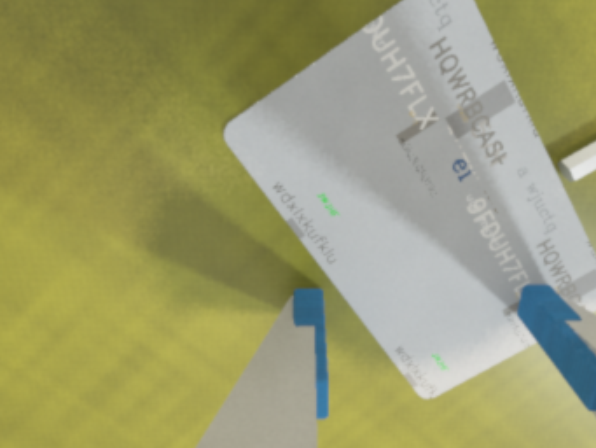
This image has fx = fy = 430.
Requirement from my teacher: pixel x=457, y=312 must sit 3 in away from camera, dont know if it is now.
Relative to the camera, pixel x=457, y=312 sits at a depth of 4 in.
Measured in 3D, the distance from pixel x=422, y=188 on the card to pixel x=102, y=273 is 3 in.
